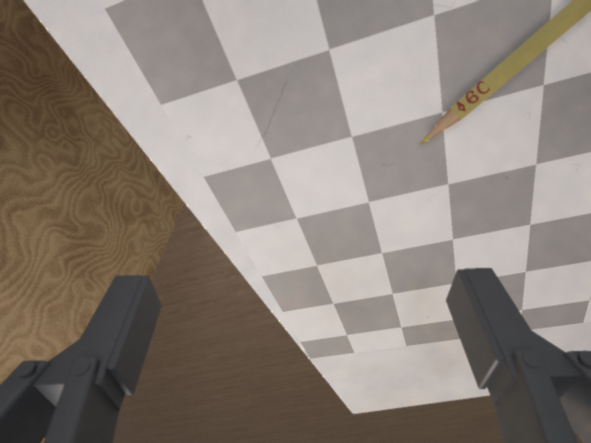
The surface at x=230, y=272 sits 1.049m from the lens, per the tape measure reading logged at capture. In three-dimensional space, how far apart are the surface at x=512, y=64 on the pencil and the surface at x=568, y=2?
0.018m
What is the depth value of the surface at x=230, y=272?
1.049m
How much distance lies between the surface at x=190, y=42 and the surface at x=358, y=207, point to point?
0.076m
